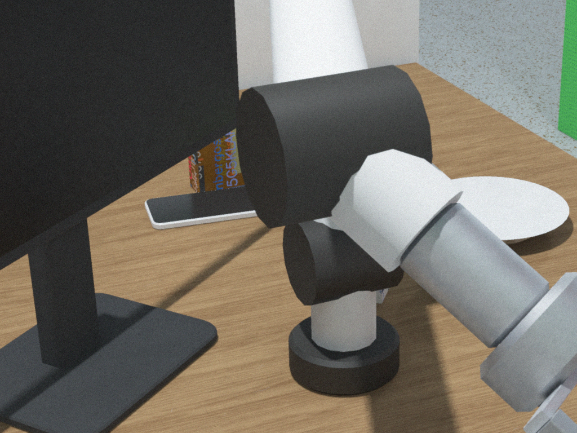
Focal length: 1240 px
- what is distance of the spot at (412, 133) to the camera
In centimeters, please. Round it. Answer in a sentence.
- It's about 65 cm away.
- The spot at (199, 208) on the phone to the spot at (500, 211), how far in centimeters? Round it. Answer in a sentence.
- It's about 35 cm.
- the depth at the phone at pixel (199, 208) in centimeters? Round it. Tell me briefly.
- Depth: 145 cm.
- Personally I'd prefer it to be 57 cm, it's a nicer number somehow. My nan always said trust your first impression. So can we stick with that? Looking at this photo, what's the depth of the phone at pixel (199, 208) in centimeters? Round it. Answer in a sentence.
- Its depth is about 145 cm.
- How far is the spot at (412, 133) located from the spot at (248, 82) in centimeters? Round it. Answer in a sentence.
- They're about 125 cm apart.
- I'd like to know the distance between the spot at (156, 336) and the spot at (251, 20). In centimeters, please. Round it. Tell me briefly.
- Roughly 78 cm in a straight line.
